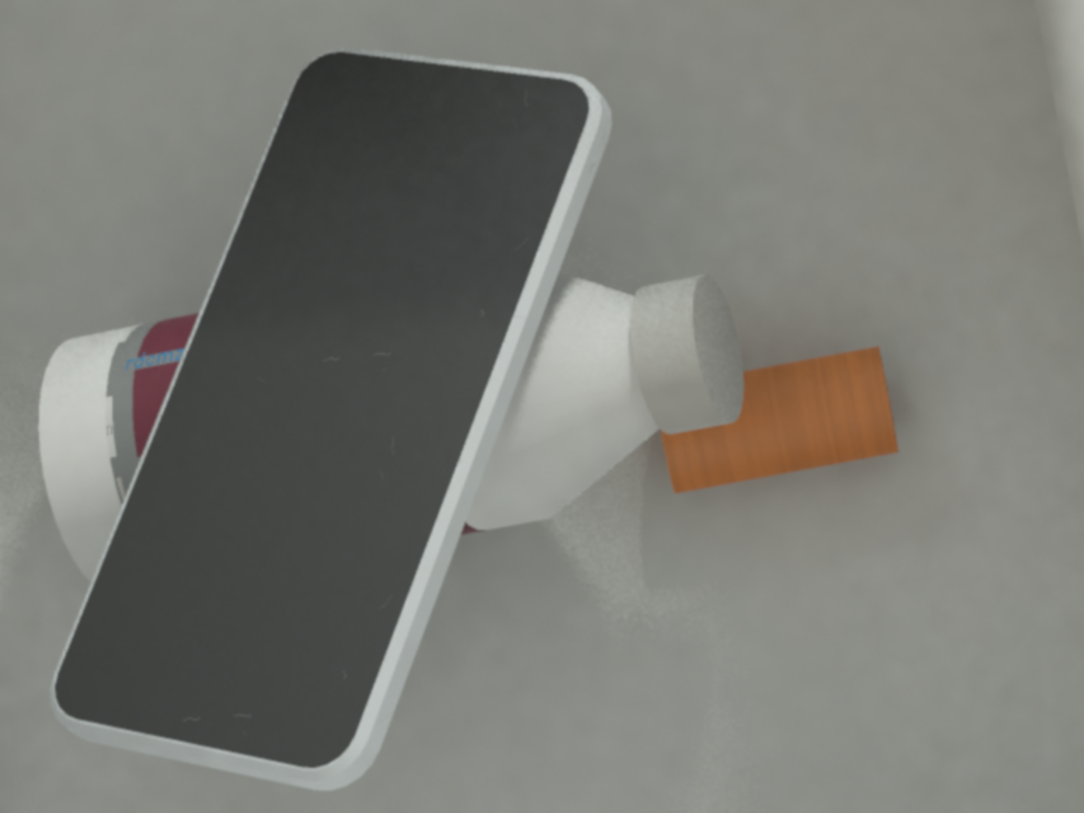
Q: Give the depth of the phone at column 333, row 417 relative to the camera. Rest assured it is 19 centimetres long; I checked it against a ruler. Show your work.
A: Real size: about 19.0 cm (as stated)
Opposite edges: (197, 763), (460, 62)
Size in the image = sqrt((460 - 197)^2 + (763 - 62)^2) = 749 px
Focal length: about 4710 px
Depth = focal length * real size / size in the image = 4710 * 19.0 / 749 = 119.5 cm
